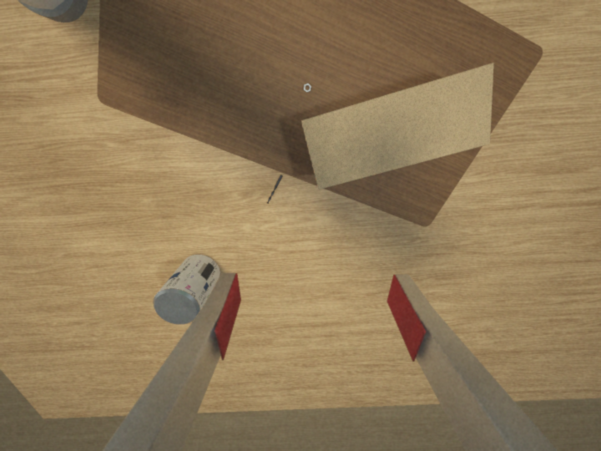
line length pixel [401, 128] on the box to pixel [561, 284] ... 52.7 centimeters
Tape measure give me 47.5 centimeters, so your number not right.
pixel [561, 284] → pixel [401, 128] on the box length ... 47.5 centimeters
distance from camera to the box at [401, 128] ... 24.8 centimeters
